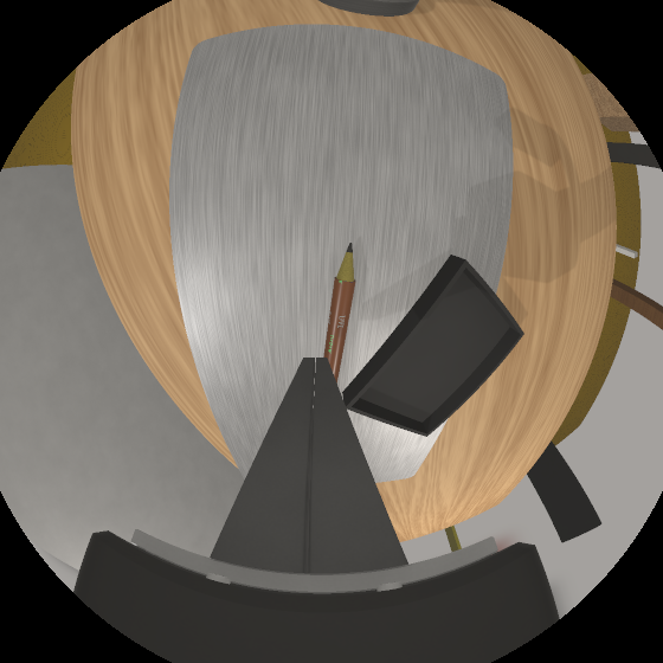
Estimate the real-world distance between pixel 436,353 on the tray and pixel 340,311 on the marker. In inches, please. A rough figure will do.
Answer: approx 4 inches
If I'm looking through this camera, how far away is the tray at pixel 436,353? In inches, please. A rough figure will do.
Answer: About 7 inches.
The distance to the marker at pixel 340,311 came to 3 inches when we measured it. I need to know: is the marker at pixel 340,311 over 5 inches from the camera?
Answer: no
